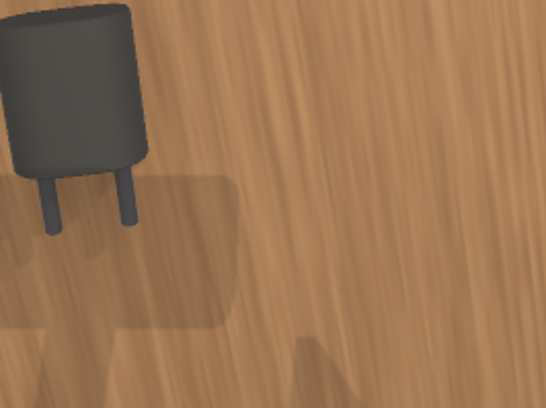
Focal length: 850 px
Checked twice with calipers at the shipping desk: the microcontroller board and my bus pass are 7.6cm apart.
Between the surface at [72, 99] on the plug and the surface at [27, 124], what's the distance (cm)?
1.2

